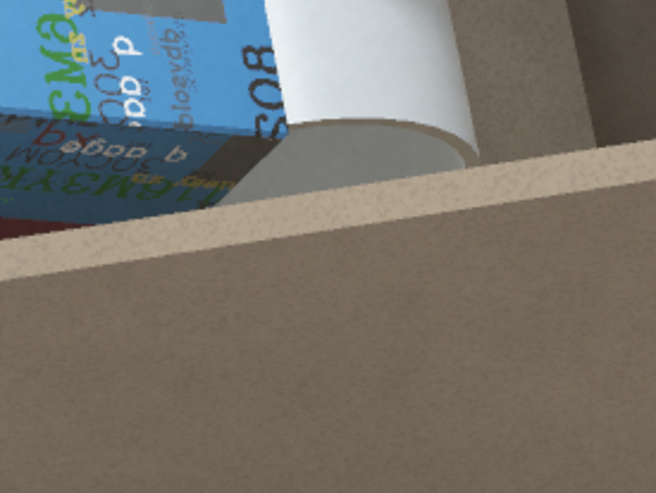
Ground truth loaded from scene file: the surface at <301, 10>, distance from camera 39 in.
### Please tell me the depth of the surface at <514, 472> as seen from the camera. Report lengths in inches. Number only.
36.6

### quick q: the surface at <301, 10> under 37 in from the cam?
no

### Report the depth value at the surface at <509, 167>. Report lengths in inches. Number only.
31.7

